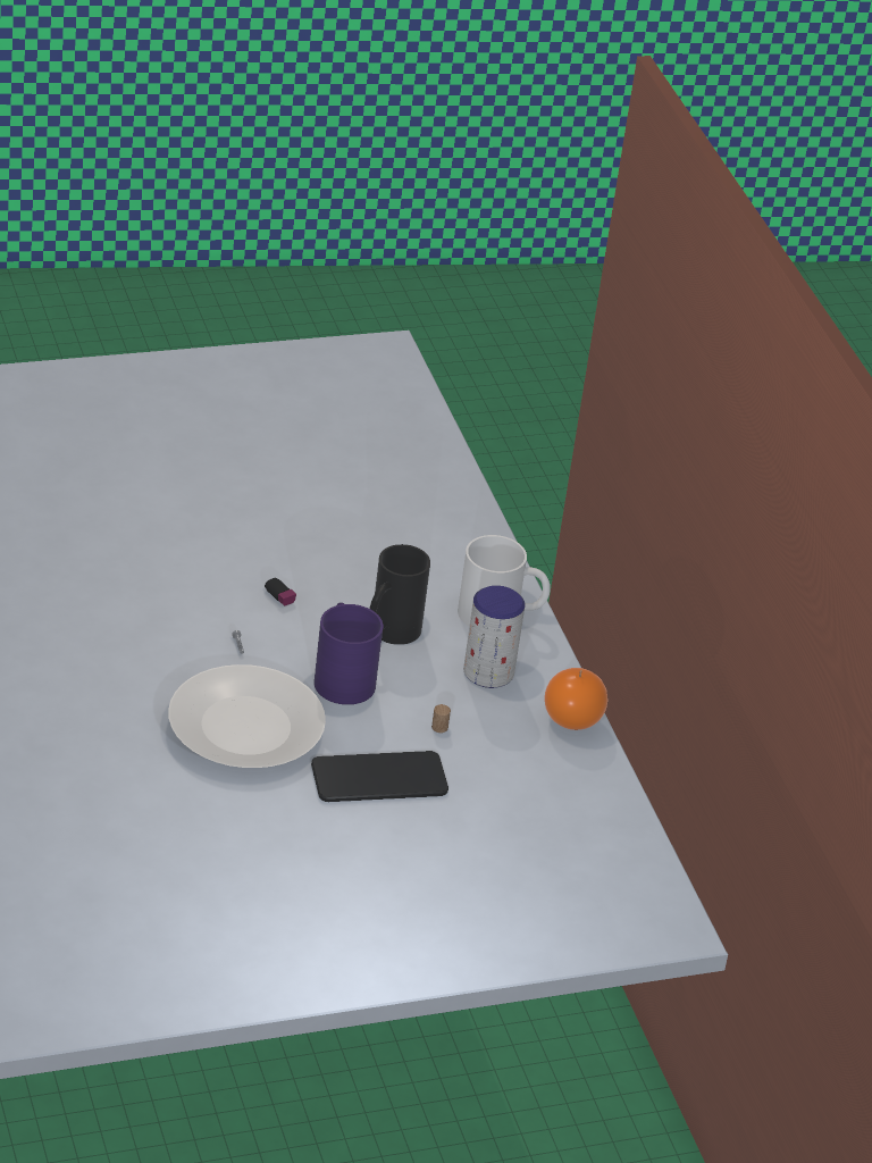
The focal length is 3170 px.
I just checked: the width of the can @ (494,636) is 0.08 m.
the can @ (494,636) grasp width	0.08 m.
